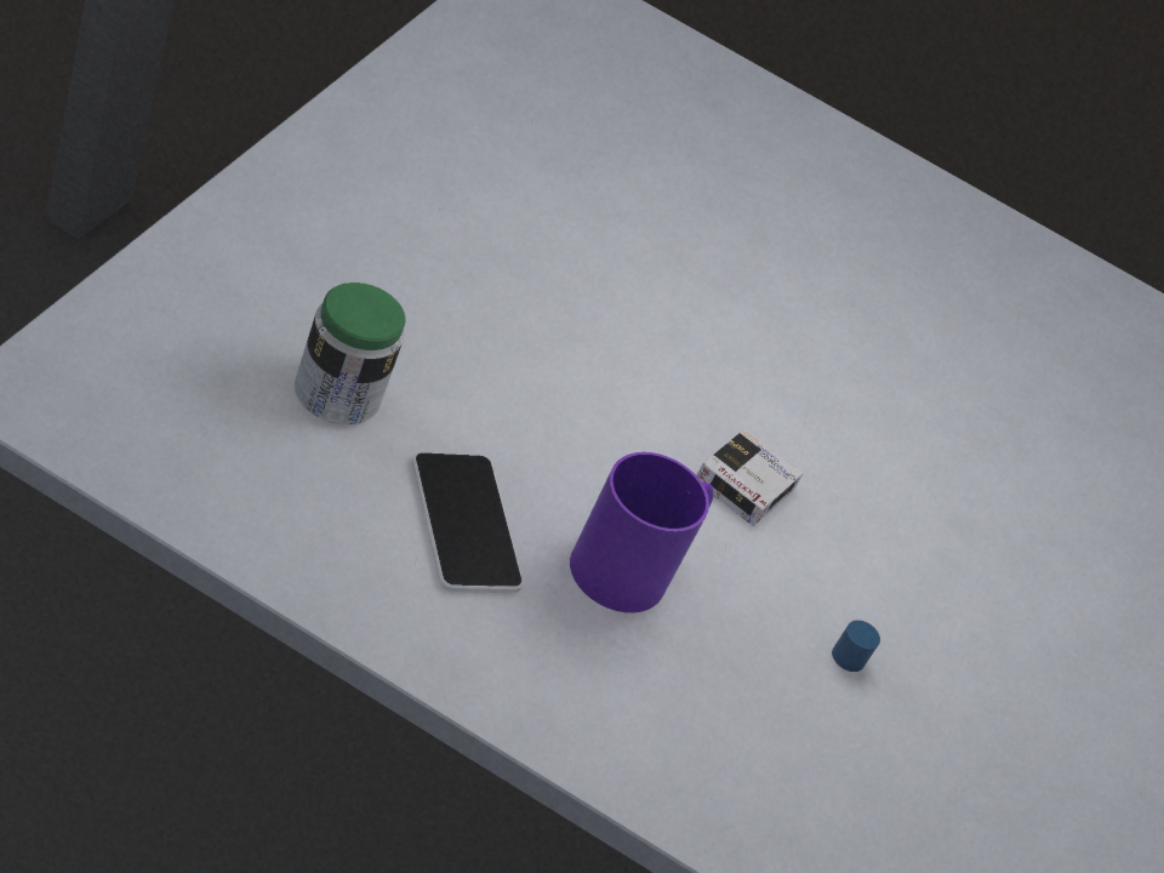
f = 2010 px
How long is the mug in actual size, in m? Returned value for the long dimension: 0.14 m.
0.14
